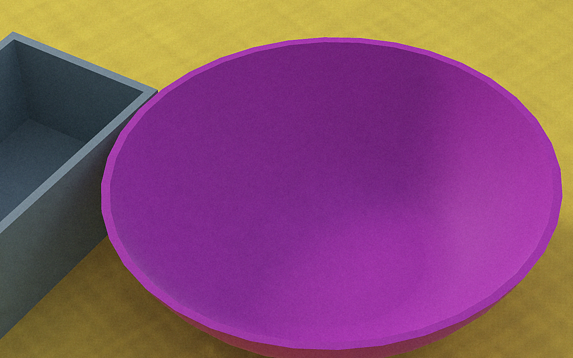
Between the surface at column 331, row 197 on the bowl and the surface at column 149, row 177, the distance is 2.7 inches.
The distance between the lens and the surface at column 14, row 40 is 23.4 inches.
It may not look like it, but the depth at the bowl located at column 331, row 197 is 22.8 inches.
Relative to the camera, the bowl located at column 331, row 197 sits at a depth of 22.8 inches.
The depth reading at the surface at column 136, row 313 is 21.5 inches.
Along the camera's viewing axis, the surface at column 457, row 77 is 22.5 inches out.
